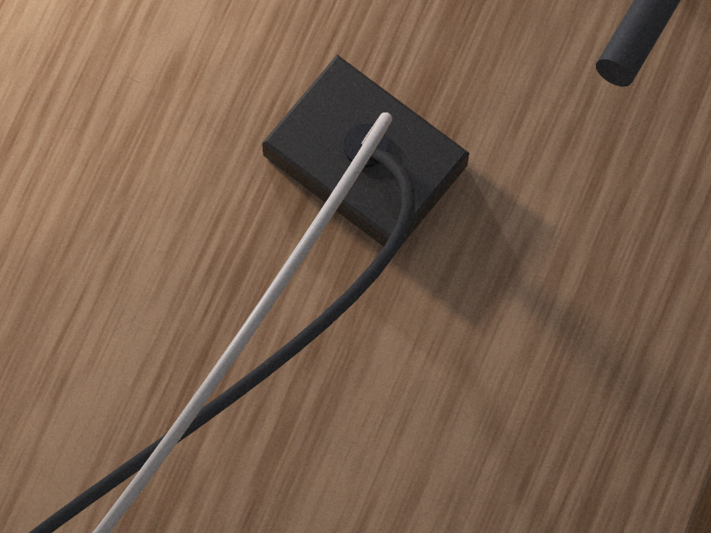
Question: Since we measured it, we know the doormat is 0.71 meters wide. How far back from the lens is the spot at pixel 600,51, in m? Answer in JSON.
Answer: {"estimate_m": 1.62}

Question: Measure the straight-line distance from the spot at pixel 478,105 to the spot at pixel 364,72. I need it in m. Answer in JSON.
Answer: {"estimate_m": 0.07}

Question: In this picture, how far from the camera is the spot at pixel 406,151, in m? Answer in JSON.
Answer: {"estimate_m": 1.58}

